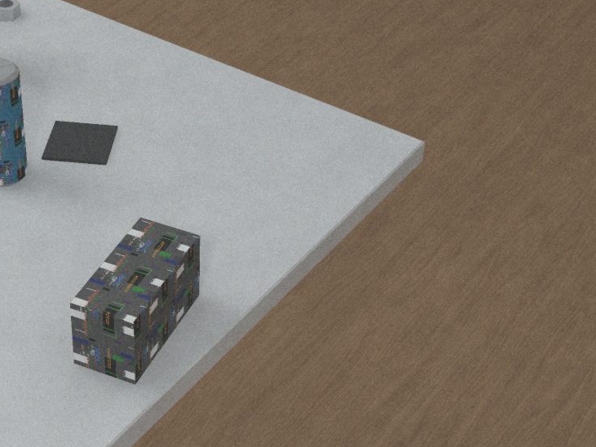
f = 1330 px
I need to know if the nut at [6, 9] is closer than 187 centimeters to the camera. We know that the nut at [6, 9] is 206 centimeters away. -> no
